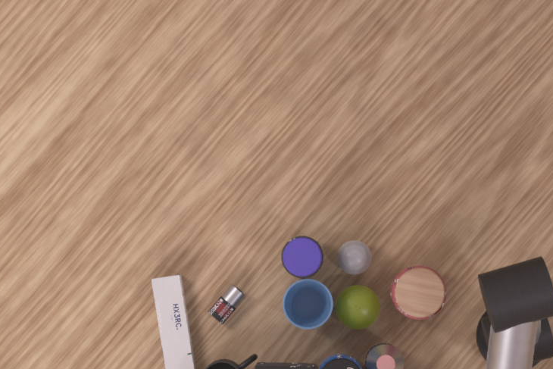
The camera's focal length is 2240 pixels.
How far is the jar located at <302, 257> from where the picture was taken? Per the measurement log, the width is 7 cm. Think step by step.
Physical size ≈ 7.0 cm, as given
Edges: (281, 256), (323, 256)
Apparent size = 323 - 281 = 42 px
Distance = focal length * physical size / apparent size = 2240 * 7.0 / 42 = 373.3 cm
